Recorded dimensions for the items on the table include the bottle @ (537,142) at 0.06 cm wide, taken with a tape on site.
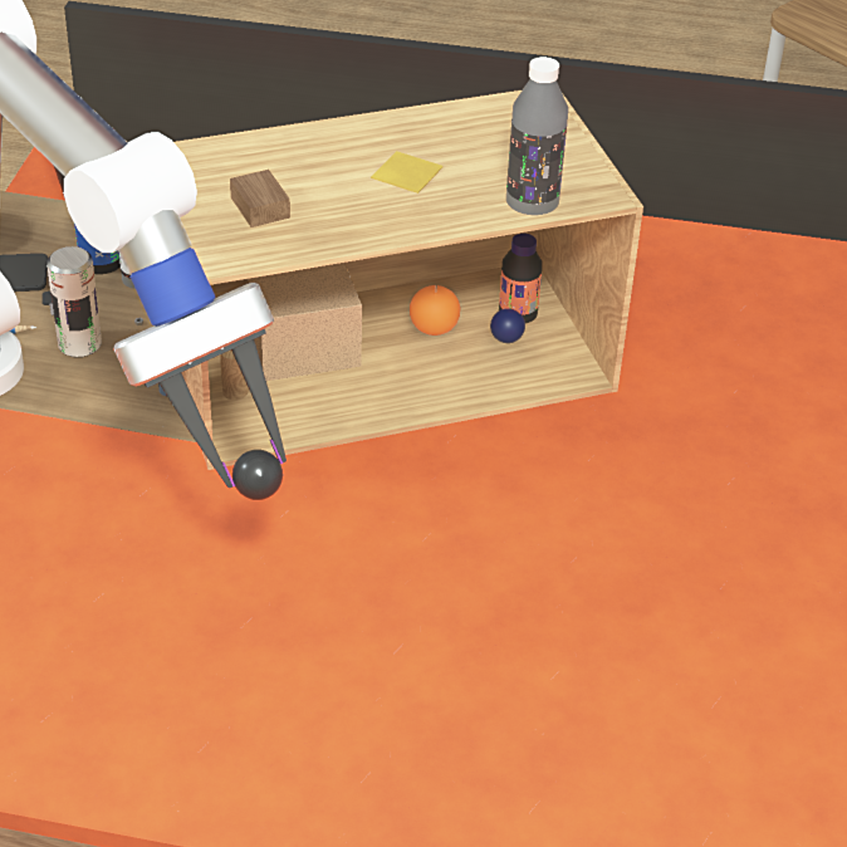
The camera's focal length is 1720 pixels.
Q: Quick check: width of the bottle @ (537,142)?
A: Roughly 0.06 m. The 0.06 cm figure must have the wrong number or unit.
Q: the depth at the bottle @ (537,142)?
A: 1.81 m
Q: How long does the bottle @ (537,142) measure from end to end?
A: 0.18 m
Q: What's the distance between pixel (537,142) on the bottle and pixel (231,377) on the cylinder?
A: 0.46 m
